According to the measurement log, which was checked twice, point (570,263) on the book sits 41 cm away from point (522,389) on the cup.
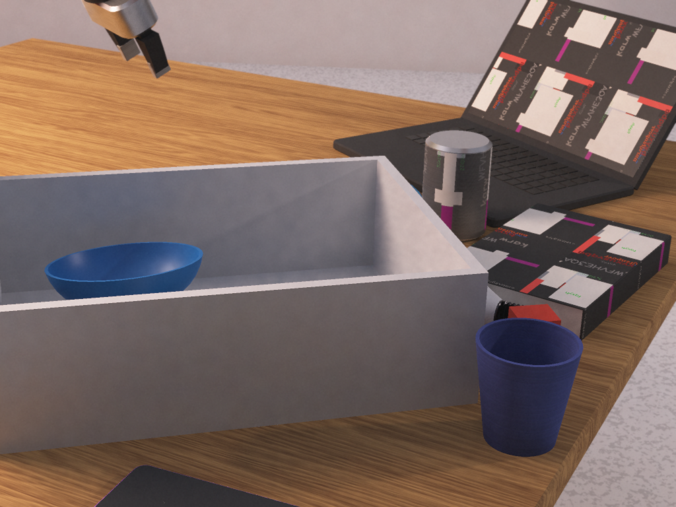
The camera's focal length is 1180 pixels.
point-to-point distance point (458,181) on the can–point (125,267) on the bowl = 47.5 cm
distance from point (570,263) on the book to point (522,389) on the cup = 41 cm
